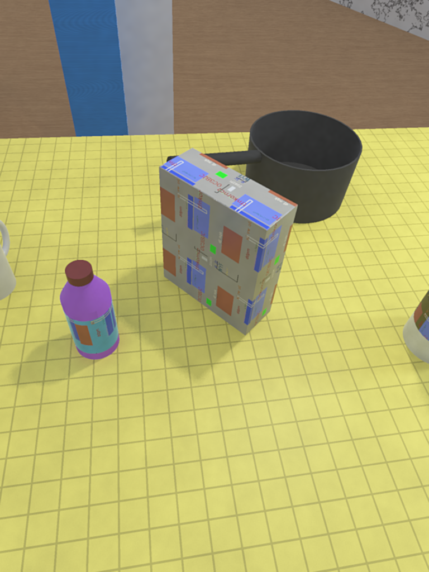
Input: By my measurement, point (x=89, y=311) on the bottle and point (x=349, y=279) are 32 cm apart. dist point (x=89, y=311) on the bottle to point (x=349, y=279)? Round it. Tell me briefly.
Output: It comes to 32 cm.
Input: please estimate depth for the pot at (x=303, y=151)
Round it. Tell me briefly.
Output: The camera is 67 cm from the pot at (x=303, y=151).
